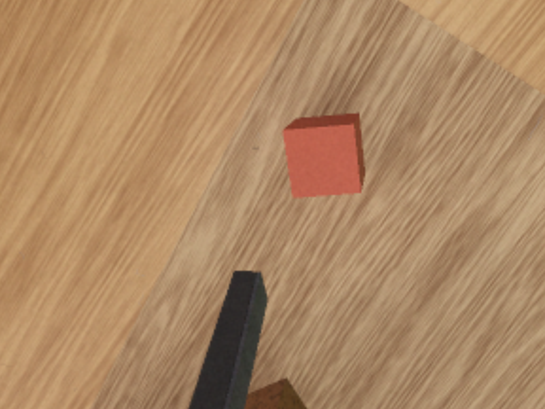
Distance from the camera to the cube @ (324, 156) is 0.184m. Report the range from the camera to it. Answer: 0.184m
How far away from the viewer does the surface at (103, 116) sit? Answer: roughly 0.229m
